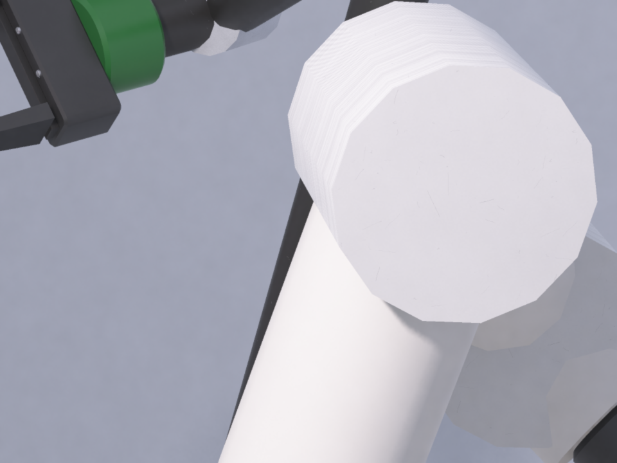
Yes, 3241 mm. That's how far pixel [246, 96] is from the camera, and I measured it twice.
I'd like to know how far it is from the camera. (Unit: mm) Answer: 3241 mm
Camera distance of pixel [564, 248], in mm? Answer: 913 mm
